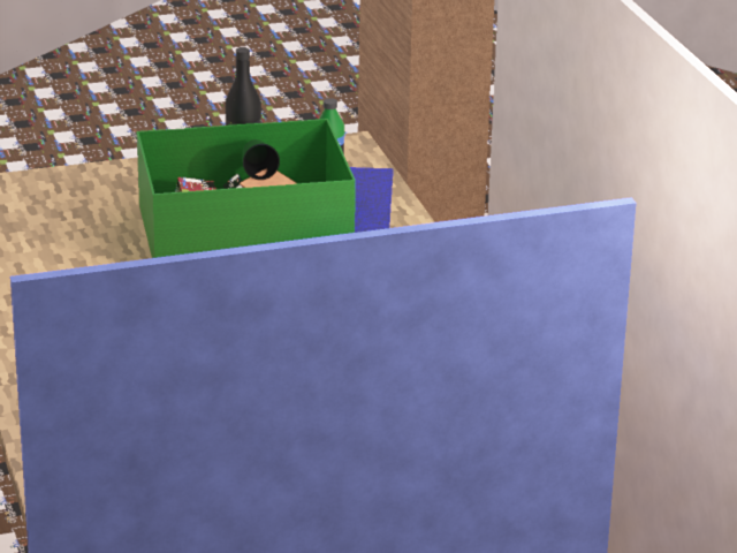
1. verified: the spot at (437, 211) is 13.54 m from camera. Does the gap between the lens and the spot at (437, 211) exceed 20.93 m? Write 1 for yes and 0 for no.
0
